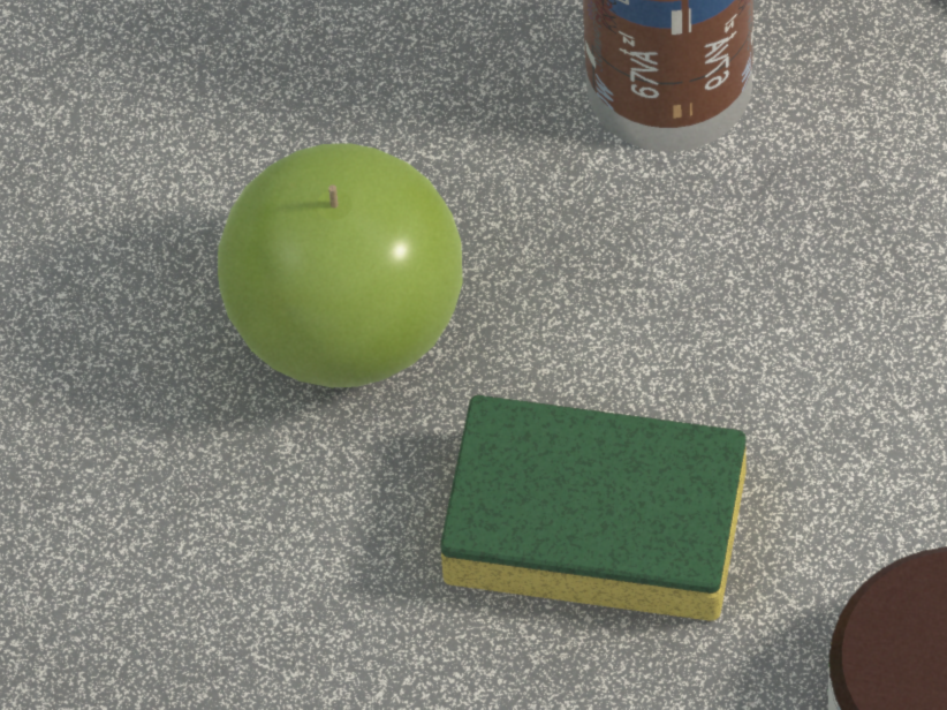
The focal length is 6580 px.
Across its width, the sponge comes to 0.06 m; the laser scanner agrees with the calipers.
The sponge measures 0.06 m across.
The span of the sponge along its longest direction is 0.09 m.
